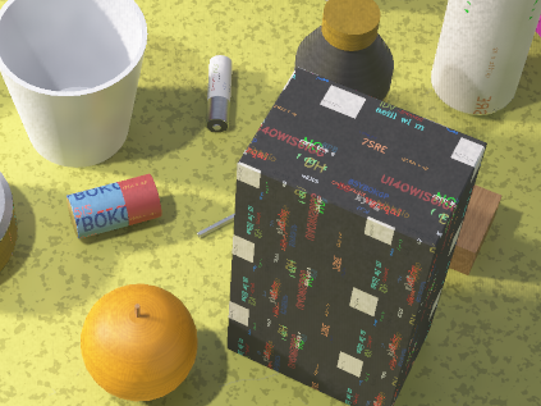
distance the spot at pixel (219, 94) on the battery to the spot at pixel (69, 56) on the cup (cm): 9.4
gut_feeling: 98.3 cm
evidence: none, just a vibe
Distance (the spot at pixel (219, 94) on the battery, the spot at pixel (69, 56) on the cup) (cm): 9.4
